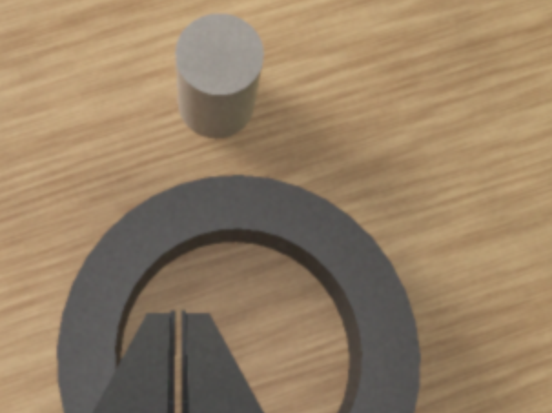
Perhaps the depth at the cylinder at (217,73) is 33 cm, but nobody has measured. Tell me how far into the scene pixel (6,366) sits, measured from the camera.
28.5 cm.
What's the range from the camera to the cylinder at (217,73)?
26.7 cm.
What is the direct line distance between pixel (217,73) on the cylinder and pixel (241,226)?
5 cm.
